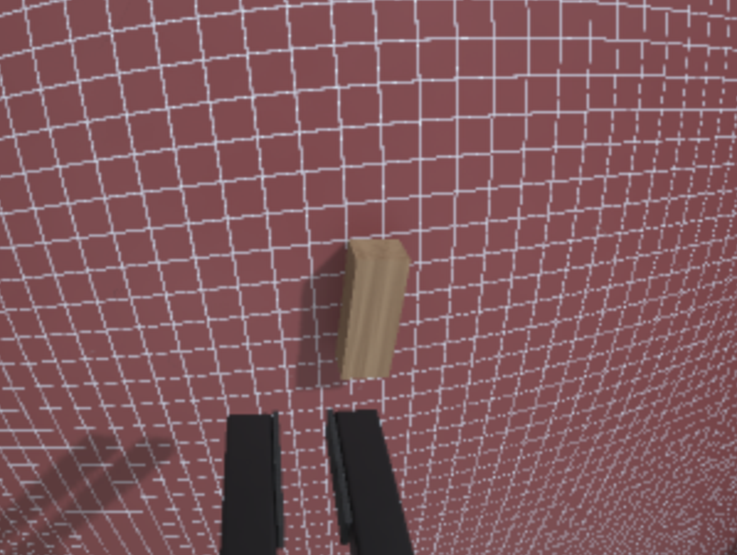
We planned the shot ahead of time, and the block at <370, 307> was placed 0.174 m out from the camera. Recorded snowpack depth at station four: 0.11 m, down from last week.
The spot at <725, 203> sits 0.211 m from the camera.
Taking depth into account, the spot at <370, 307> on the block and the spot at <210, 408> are 0.082 m apart.
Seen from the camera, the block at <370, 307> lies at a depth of 0.174 m.
